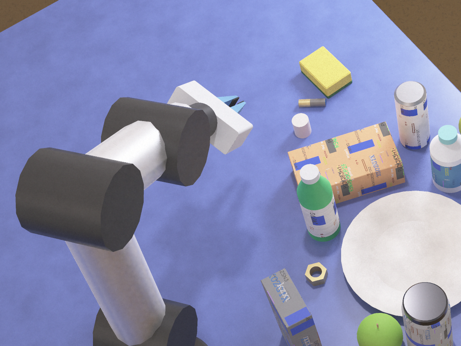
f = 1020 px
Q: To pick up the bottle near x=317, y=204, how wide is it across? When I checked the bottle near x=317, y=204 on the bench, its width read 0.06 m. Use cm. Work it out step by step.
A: True span = 6.0 cm, as given
There's nothing to calculate: the width is 6.0 cm.
